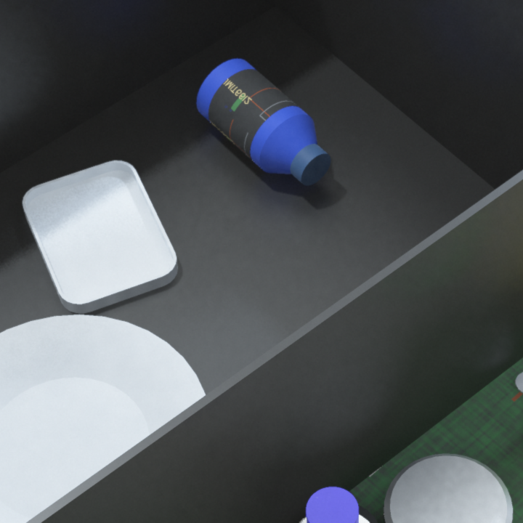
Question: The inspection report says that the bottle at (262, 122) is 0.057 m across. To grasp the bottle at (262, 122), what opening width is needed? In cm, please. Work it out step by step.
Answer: Real size = 5.7 cm (as stated)
Answer: 5.7 cm
